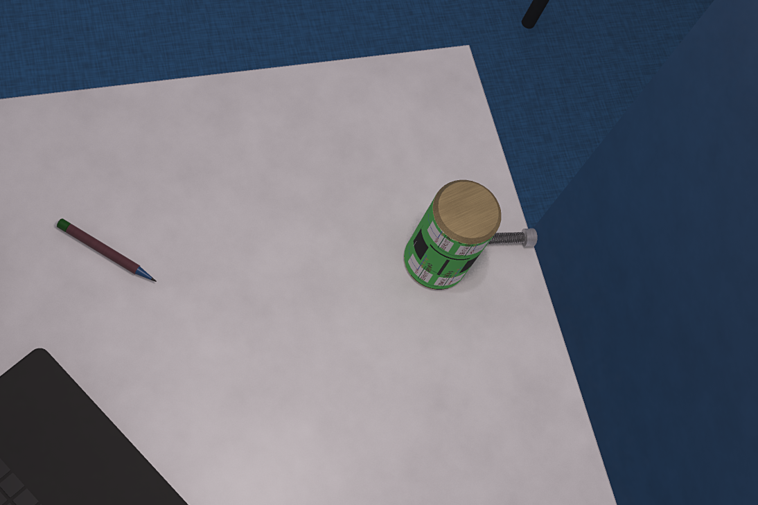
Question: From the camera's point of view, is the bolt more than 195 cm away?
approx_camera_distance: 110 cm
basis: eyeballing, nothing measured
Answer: no

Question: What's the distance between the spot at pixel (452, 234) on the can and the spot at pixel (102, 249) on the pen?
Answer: about 33 cm

